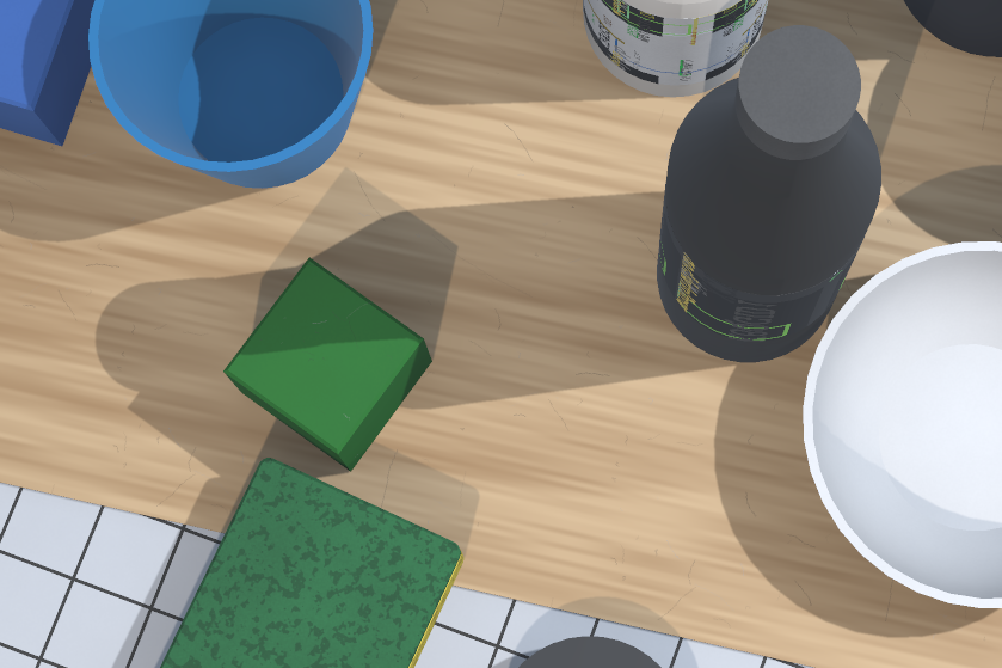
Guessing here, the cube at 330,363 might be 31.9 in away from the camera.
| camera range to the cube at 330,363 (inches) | 31.6 |
